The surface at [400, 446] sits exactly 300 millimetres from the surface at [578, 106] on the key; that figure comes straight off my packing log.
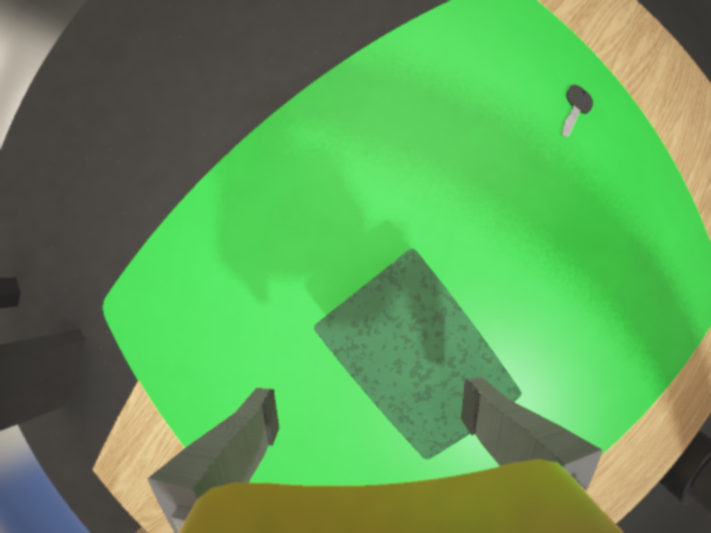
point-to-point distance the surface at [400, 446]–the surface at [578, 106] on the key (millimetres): 300
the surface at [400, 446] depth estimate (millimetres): 202
